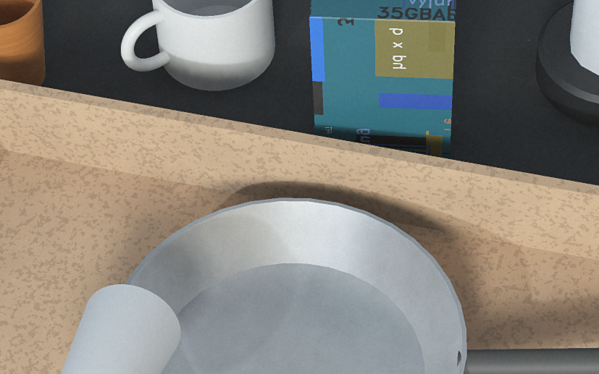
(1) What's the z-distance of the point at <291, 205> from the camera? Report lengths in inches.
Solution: Approx. 50.5 inches
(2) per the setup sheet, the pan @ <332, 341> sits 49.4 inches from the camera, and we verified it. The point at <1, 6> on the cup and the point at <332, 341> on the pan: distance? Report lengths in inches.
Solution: Approx. 15 inches
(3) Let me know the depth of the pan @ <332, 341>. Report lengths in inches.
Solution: 49.4 inches
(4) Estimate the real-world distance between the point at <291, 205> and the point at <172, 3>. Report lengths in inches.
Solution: Approx. 9.5 inches
